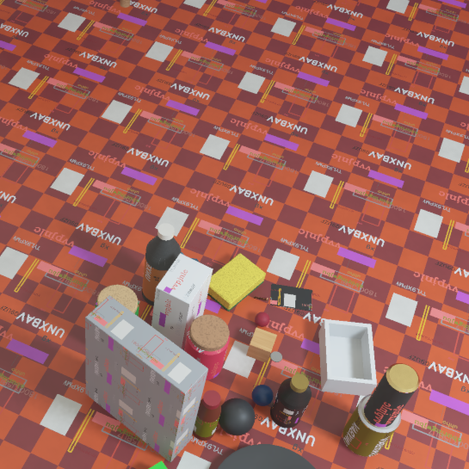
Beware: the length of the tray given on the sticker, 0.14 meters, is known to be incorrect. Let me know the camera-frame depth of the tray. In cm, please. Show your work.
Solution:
Actual span ≈ 14.1 cm
Edges: (346, 322), (349, 393)
Span in pixels = √((349 − 346)² + (393 − 322)²) = 71 px
Focal length ≈ 790 px
Distance from the camera = focal length × actual span / span in pixels = 790 × 14.1 / 71 = 156.9 cm
